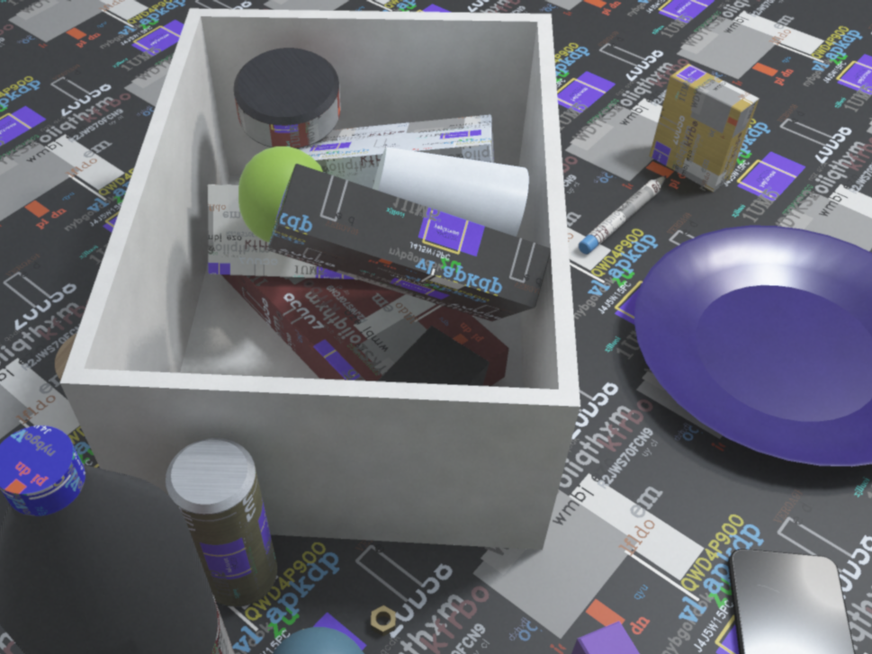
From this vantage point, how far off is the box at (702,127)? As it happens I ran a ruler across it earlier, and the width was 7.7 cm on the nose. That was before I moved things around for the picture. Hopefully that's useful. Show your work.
Real size ≈ 7.7 cm (your figure)
Opposite edges: (660, 113), (742, 143)
Apparent size = √((742 − 660)² + (143 − 113)²) = 87 px
Focal length ≈ 930 px
Depth = focal length × real size ÷ apparent size = 930 × 7.7 ÷ 87 = 82.3 cm
